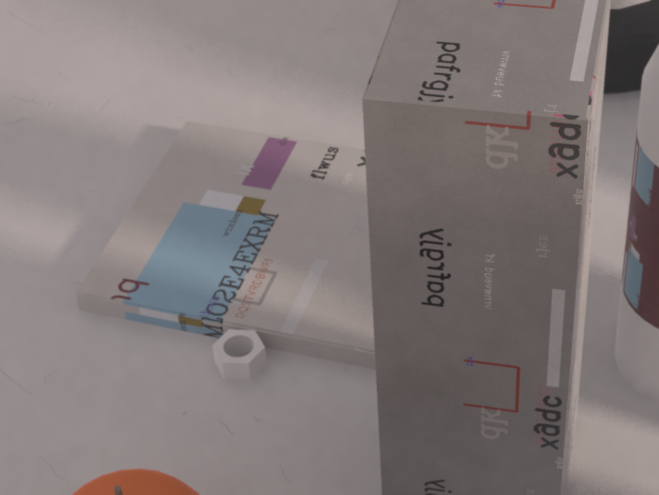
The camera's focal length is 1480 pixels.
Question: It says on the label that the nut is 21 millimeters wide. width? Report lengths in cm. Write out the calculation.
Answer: Physical size = 2.1 cm (from the question)
No estimate is needed, so the answer is 2.1 cm.
